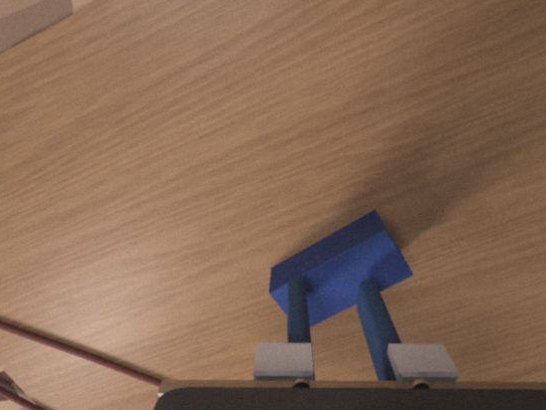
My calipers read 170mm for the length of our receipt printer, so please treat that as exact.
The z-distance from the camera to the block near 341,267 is 168mm.
